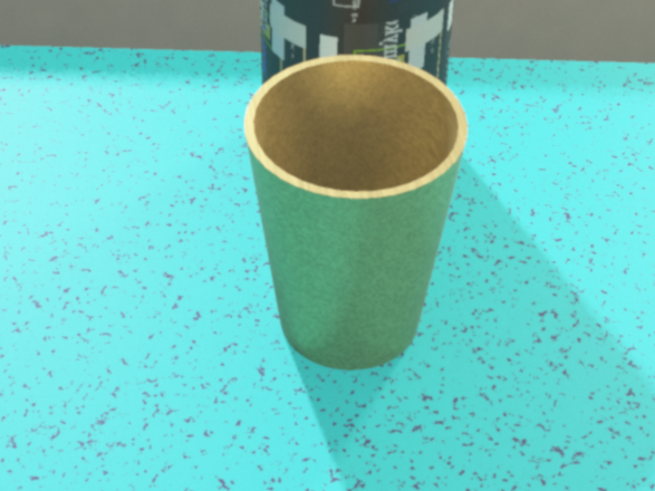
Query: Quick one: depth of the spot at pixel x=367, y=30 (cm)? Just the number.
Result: 55
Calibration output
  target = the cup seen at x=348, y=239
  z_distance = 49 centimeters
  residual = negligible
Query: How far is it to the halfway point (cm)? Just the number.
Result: 24.5
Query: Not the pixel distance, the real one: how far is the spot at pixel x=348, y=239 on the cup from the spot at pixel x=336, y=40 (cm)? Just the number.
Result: 9.9
